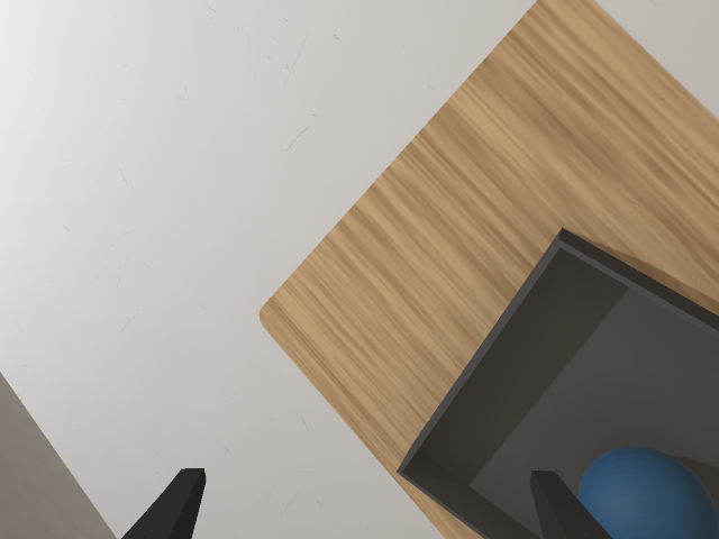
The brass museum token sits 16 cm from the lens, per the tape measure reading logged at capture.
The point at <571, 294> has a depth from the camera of 24.8 cm.
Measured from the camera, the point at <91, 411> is 45.3 cm away.
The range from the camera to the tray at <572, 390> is 26 cm.
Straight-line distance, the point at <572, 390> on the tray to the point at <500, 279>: 6.9 cm.
